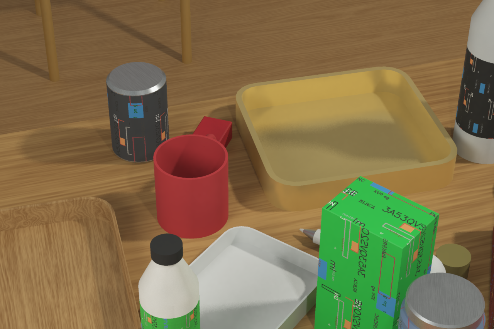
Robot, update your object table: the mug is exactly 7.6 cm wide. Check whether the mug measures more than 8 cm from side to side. No.
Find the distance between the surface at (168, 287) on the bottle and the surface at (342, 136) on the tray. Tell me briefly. Straight line: 43.6 cm.
